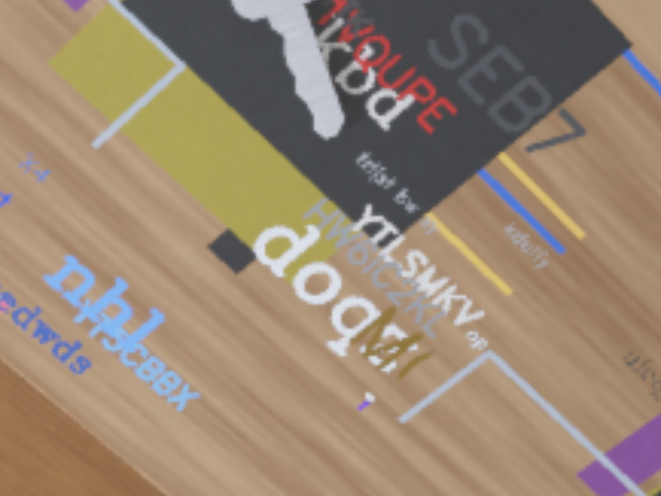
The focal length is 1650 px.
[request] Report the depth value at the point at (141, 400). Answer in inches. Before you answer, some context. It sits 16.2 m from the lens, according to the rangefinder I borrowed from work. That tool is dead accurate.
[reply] I think there's been a mix-up: it looks like 16.2 inches, not 16.2 m.
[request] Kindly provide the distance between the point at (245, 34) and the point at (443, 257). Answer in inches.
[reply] ~2.9 inches
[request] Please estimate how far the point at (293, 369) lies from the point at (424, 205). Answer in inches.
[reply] ~2.1 inches
